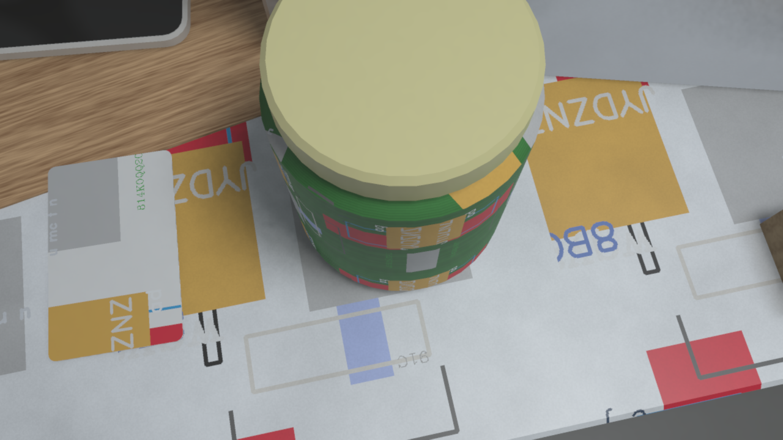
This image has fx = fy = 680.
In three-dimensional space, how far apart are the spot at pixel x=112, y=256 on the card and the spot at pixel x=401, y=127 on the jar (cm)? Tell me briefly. Just about 16.4 centimetres.
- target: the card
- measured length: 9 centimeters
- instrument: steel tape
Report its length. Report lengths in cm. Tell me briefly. Using the given value, 9 centimetres.
